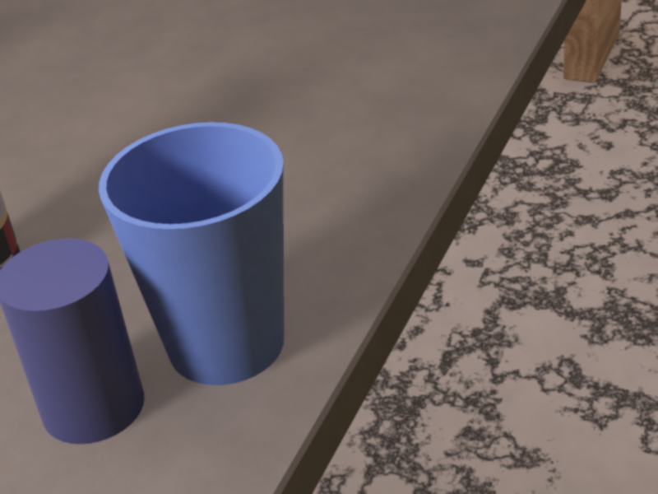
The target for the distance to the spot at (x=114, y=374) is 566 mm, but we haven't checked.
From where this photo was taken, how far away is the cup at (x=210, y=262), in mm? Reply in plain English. The distance from the camera to the cup at (x=210, y=262) is 472 mm.
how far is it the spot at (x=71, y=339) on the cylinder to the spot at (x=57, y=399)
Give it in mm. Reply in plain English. In the real scene, the spot at (x=71, y=339) on the cylinder and the spot at (x=57, y=399) are separated by 34 mm, point to point.
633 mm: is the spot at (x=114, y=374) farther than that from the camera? no
